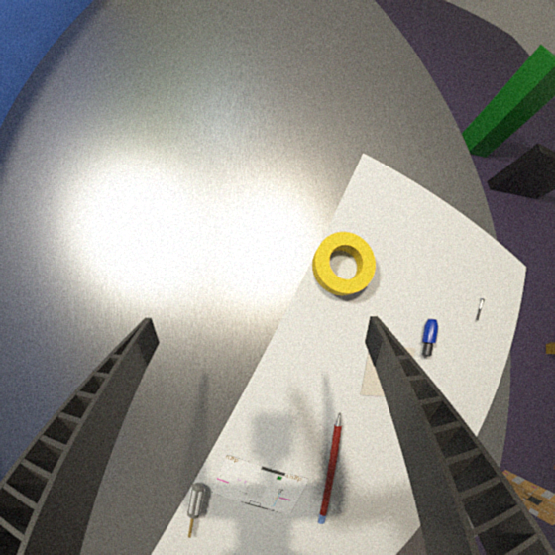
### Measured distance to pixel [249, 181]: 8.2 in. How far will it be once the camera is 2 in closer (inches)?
6.2 in

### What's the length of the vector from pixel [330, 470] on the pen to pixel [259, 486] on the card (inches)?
About 2.2 in

